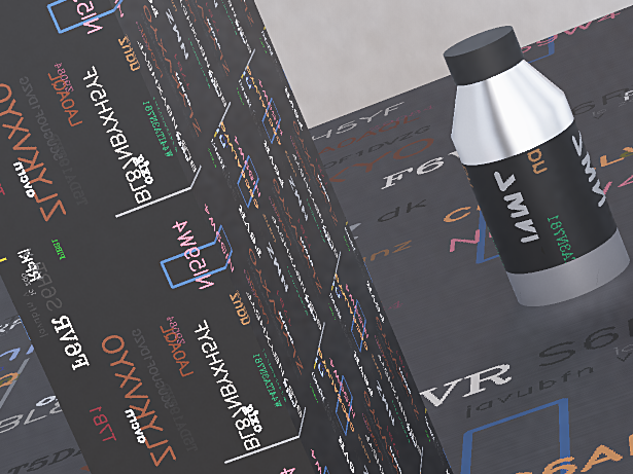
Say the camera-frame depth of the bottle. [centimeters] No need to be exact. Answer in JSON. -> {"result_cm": 98}
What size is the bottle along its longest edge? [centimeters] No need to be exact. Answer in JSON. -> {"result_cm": 11}
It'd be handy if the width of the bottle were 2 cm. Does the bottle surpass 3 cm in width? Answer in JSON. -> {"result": true}
